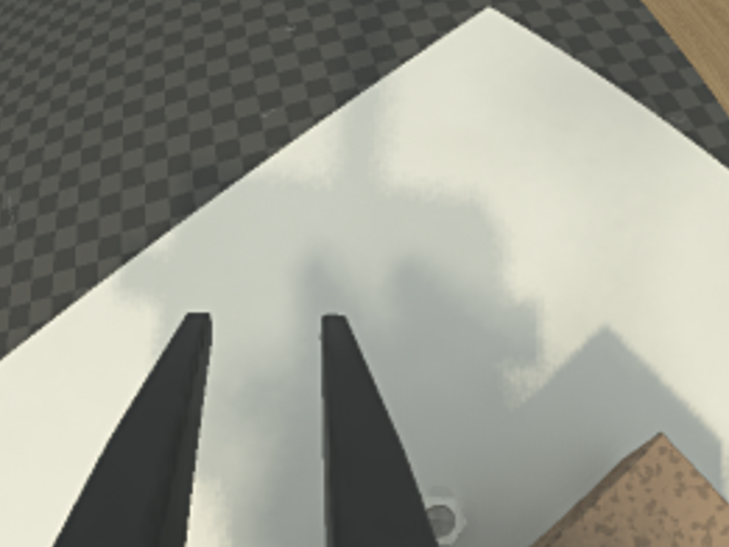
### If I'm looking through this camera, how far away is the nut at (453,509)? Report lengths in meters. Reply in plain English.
Around 0.154 meters.

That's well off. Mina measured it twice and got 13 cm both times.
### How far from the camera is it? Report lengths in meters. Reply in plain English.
It's 0.13 meters, as stated.

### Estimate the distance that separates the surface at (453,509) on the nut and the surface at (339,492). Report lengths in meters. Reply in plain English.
Straight line: 0.063 meters.

